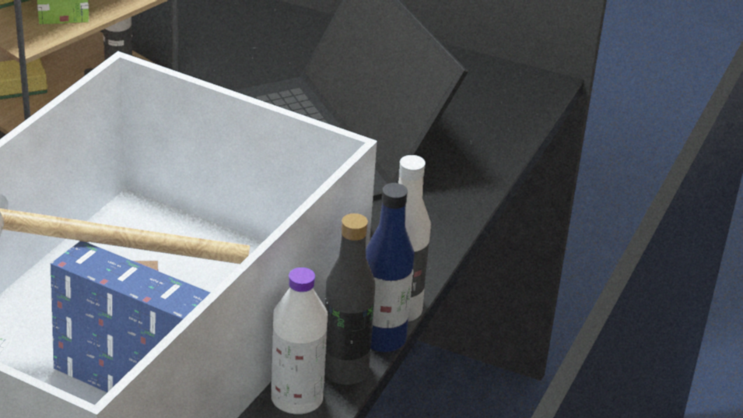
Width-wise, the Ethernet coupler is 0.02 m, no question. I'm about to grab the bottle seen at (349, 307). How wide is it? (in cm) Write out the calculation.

Depth ≈ 203.3 cm
Endpoints: (325, 297), (374, 300)
Span in the image = √((374 - 325)² + (300 - 297)²) = 49 px
Focal length ≈ 1690 px
Physical span = depth × span in the image / focal length = 203.3 × 49 / 1690 = 5.9 cm
